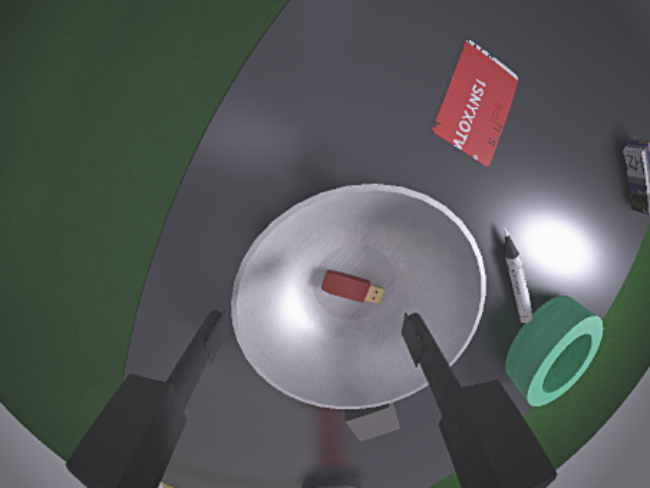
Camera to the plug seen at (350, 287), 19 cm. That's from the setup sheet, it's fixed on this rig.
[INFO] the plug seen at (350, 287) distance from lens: 19 cm.
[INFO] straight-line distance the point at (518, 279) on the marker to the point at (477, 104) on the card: 14.4 cm.
